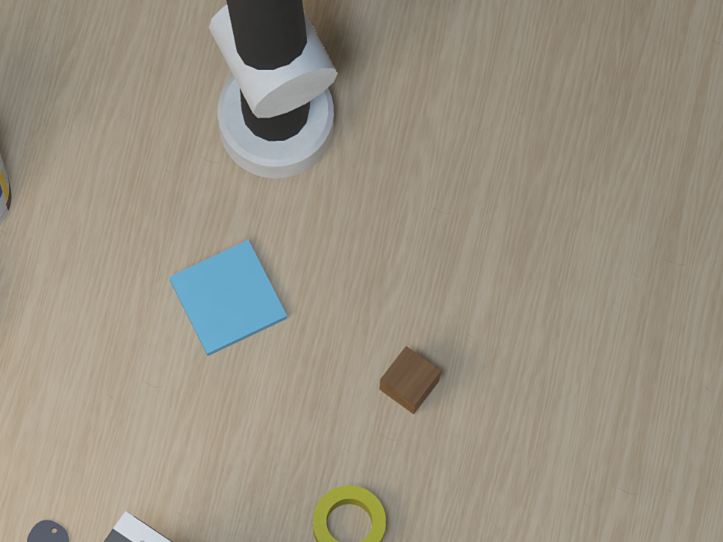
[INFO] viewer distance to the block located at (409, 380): 7.1 feet
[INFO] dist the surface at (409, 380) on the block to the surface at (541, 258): 0.5 feet
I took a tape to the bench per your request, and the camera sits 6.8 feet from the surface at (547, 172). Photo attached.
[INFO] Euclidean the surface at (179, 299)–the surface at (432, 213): 0.6 feet
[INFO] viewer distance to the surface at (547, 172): 6.8 feet
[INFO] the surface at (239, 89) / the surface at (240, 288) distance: 0.4 feet
